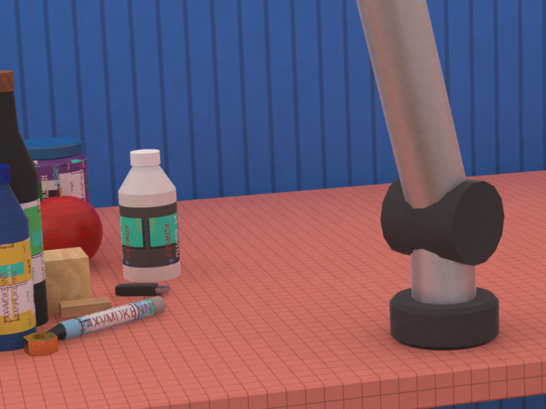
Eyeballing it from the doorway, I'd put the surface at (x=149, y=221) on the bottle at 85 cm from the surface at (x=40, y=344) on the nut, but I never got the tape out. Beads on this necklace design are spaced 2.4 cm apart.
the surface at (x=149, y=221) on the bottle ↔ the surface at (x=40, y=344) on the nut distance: 27 cm
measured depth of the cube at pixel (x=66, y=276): 133 cm
